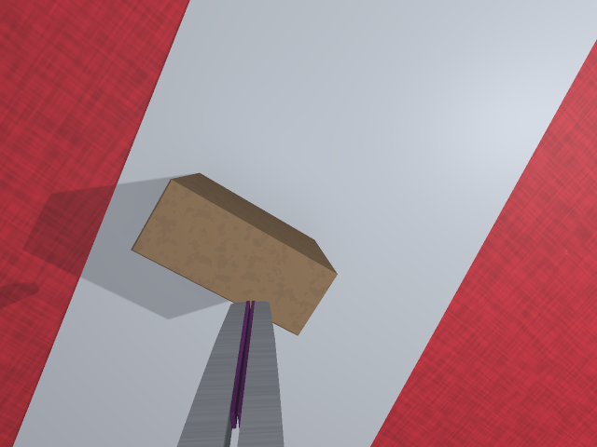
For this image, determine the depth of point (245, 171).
approx. 8.4 inches
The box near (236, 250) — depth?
approx. 5.9 inches
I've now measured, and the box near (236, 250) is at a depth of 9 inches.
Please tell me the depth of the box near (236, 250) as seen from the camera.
9 inches
